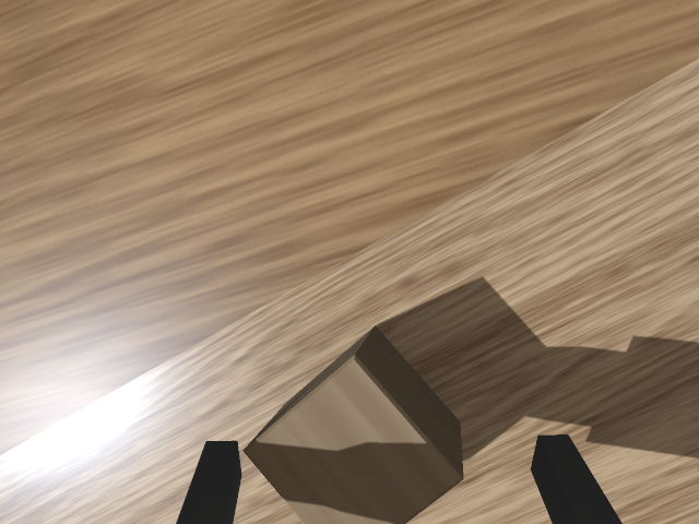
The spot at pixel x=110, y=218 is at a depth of 155 millimetres.
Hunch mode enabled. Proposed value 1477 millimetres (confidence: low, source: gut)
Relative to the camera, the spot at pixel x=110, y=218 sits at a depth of 155 millimetres.
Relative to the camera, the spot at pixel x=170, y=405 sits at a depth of 153 millimetres.
